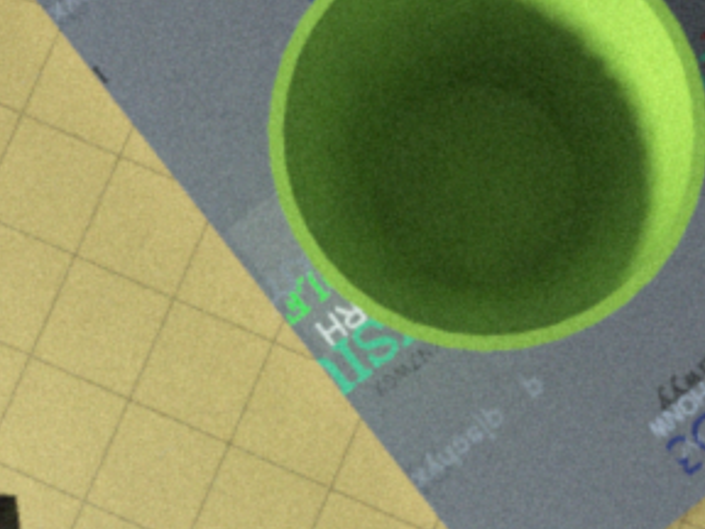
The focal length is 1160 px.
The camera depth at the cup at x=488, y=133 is 32.1 cm.
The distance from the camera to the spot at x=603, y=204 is 29 cm.
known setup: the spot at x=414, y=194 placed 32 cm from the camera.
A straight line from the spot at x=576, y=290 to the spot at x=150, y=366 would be 13.8 cm long.
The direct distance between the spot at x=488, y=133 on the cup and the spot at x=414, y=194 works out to 2.6 cm.
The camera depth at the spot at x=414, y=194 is 32 cm.
